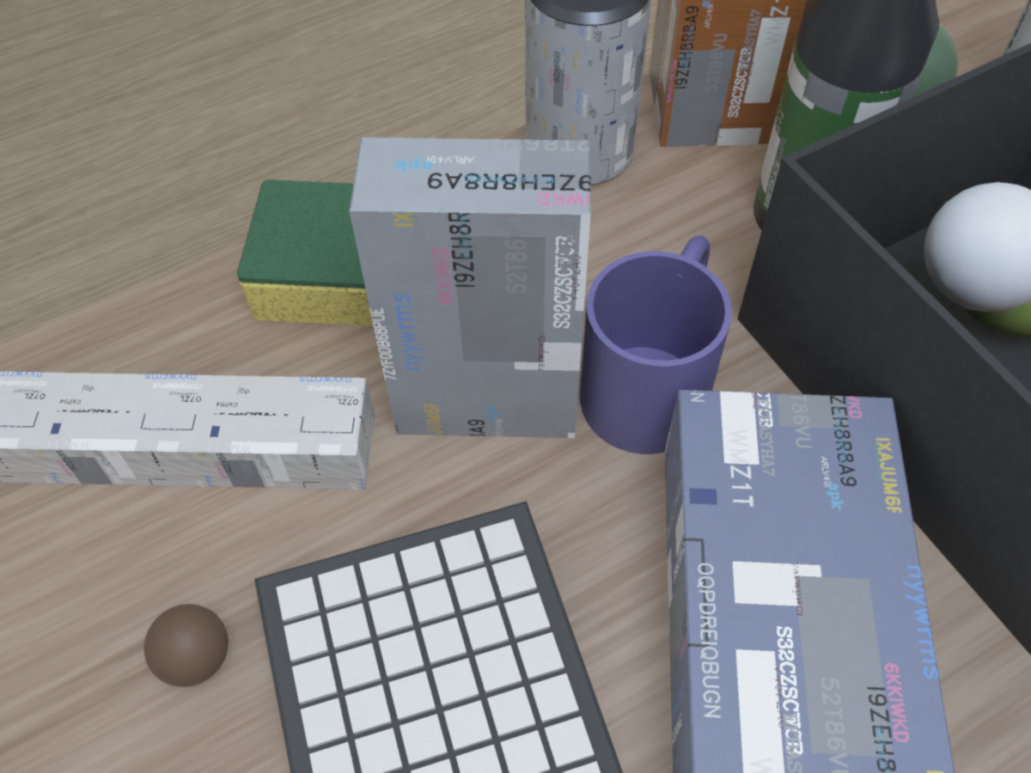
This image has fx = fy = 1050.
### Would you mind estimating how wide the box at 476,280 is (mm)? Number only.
90

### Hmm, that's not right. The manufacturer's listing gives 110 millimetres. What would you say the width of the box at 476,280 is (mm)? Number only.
110

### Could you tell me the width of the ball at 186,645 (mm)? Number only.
42

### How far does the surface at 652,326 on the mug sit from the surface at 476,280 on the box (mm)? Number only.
176

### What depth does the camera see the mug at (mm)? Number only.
661

